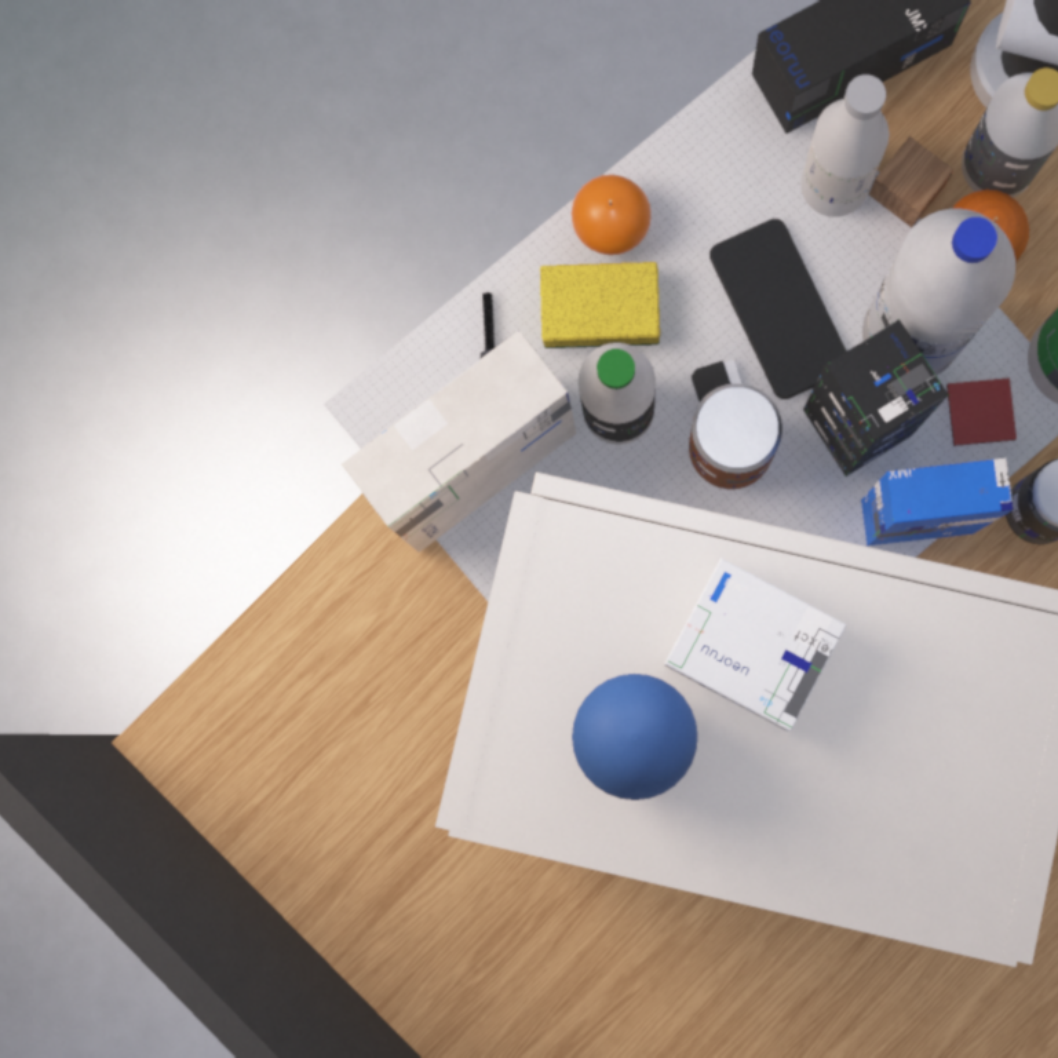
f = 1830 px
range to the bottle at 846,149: 146.8 centimetres
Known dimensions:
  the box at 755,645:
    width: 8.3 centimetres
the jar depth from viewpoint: 146.9 centimetres
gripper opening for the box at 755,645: 8.3 centimetres
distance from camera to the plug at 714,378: 159.3 centimetres
